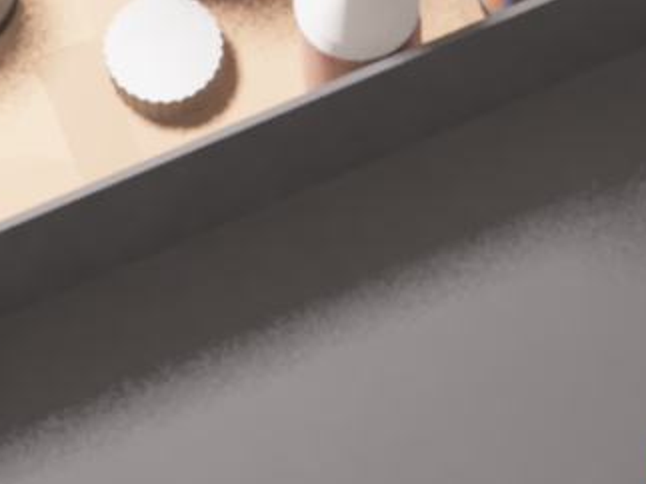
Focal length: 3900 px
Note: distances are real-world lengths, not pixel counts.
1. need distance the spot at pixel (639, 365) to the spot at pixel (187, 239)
23 centimeters.
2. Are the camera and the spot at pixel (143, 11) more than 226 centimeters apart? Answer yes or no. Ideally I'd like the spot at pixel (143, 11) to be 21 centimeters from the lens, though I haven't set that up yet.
No.
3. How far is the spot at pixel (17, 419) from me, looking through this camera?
188 centimeters.
